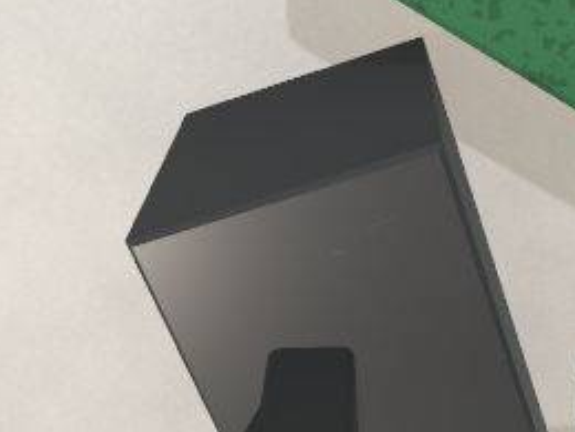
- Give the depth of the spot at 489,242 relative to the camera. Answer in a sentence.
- Its depth is about 16.7 cm.
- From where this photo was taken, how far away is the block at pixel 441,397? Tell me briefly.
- Close to 12.6 cm.
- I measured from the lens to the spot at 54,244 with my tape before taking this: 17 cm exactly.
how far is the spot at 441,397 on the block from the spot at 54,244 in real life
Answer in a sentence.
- I get 7.6 cm.
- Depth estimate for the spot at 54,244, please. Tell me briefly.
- 17 cm from the camera.
